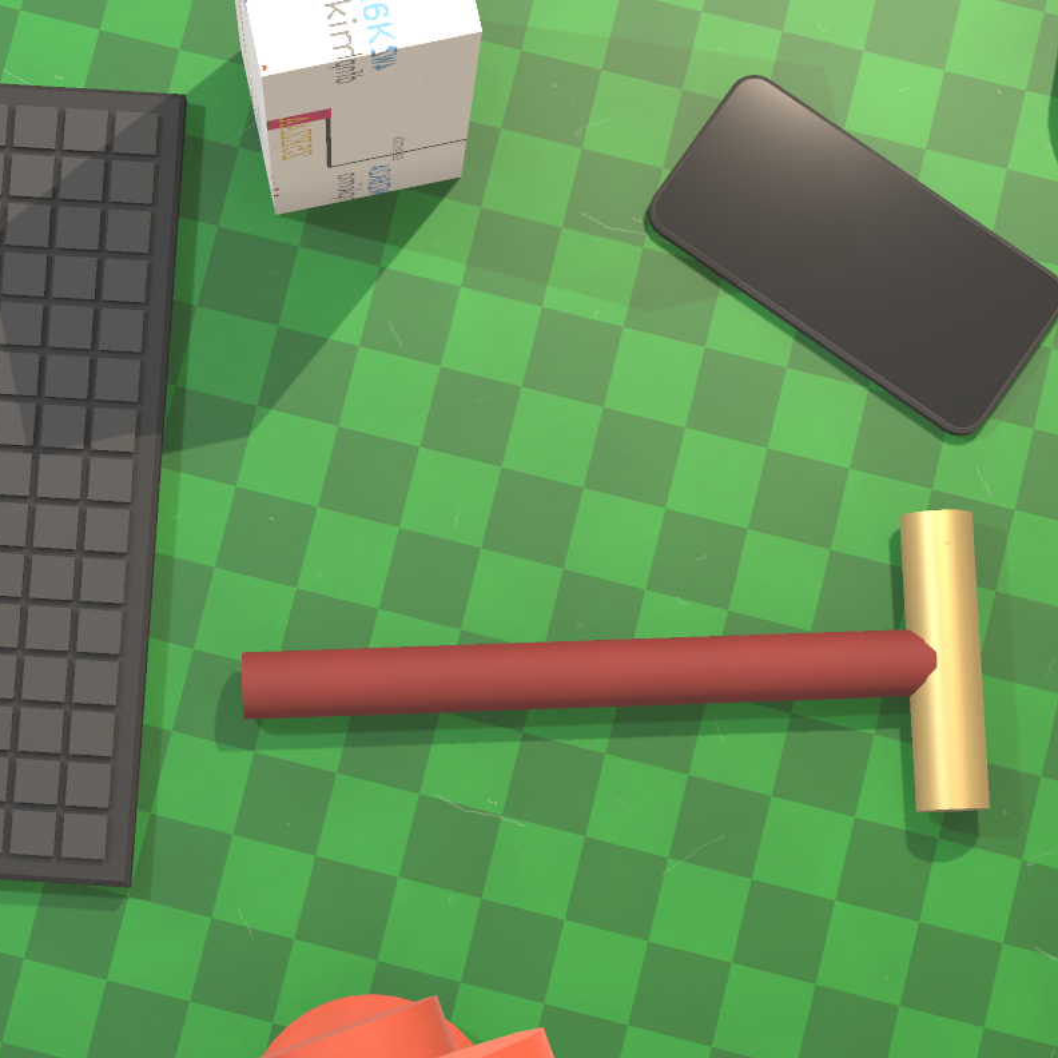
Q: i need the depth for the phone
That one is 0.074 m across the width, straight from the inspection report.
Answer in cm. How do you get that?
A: Real span: about 7.4 cm (given)
Edge pixels: (802, 333), (910, 176)
Span in the image = sqrt((910 - 802)^2 + (333 - 176)^2) = 191 px
Focal length: about 3100 px
Depth = focal length * real span / span in the image = 3100 * 7.4 / 191 = 120.1 cm
